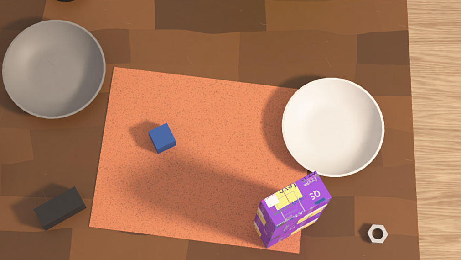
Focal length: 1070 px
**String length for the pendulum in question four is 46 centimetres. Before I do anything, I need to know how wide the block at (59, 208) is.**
4 centimetres.

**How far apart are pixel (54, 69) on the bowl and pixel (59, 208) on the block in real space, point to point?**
22 centimetres.

